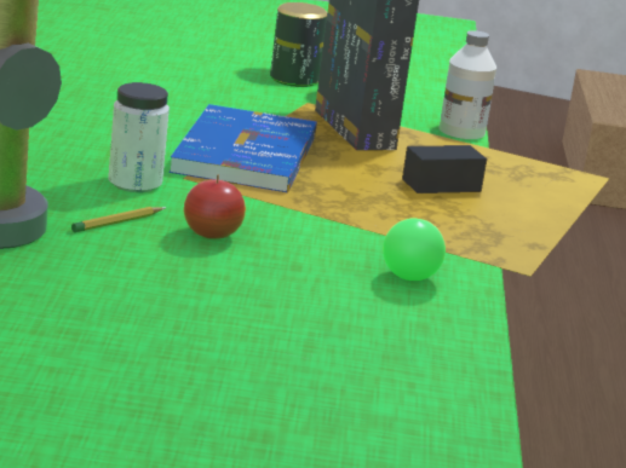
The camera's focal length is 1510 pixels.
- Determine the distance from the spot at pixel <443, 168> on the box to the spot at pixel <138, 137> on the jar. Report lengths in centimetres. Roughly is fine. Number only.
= 39
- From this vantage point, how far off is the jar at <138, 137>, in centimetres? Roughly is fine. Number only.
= 174
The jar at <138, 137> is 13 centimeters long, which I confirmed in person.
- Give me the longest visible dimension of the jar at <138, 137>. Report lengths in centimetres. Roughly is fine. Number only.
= 13
